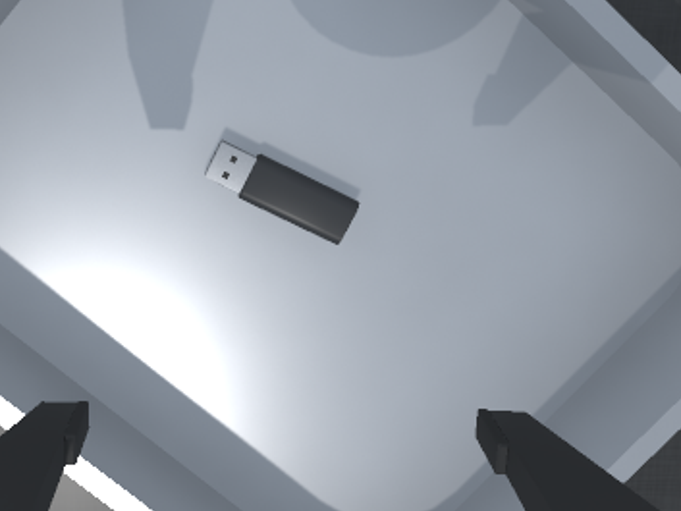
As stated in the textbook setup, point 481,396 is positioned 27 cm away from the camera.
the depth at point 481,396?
The camera is 27 cm from point 481,396.
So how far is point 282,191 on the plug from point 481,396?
Straight line: 10 cm.
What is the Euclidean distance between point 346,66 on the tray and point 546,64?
It comes to 6 cm.
